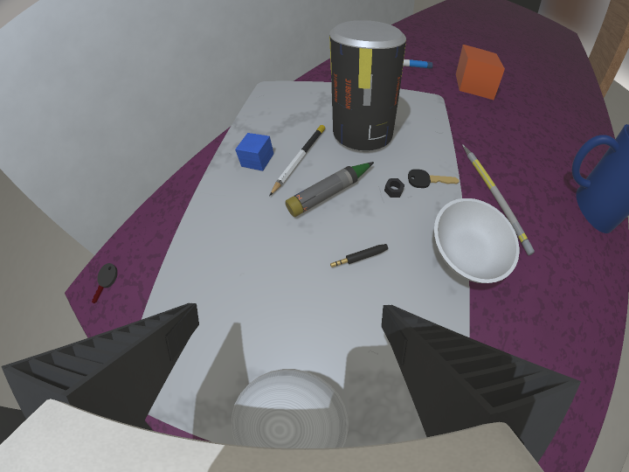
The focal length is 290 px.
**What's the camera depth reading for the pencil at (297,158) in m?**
0.285m

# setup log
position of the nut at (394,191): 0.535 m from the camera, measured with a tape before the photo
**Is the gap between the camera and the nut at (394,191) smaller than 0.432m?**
no

